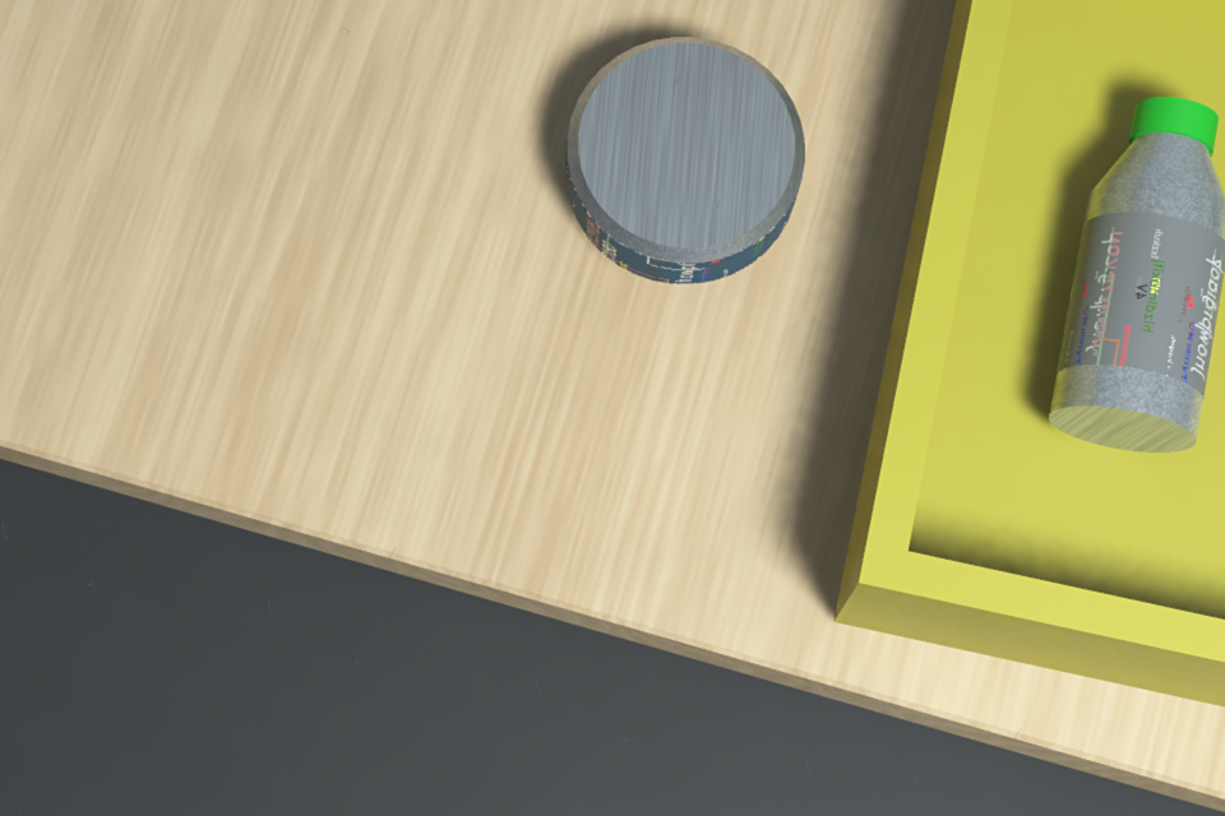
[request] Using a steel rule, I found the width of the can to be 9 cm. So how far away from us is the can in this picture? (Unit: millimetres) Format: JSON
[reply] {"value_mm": 1013}
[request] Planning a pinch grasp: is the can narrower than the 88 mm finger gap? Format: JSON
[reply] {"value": false}
